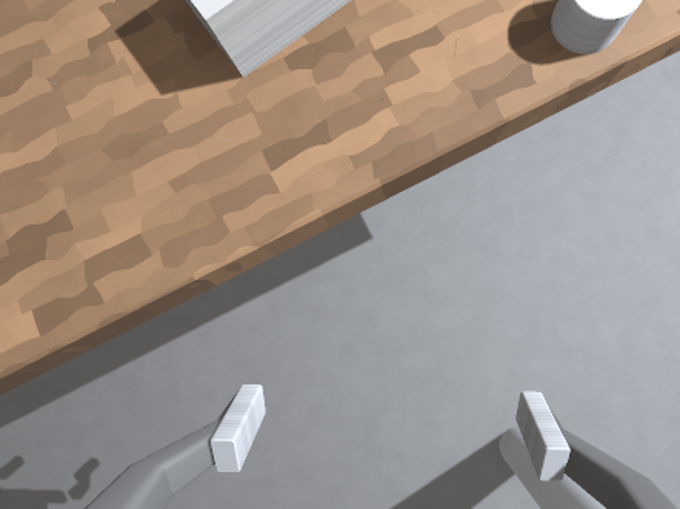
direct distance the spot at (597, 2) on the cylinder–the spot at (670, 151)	104 centimeters
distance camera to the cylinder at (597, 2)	18.5 centimeters
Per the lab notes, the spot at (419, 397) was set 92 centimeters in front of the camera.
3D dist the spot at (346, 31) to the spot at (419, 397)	85.7 centimeters
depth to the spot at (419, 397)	92 centimeters
